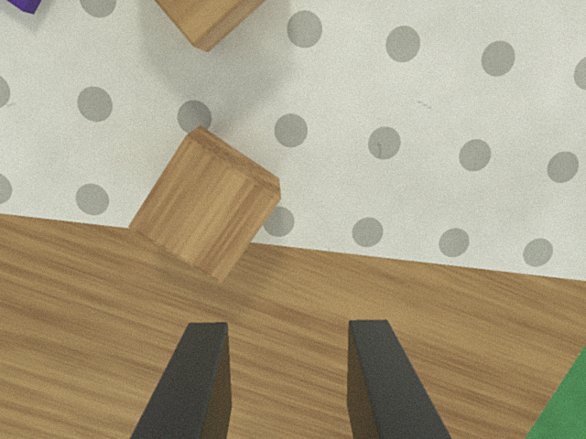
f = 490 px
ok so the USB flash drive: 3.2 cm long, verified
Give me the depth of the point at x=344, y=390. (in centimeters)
21.3
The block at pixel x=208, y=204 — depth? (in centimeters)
15.2
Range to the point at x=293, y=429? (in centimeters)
21.8
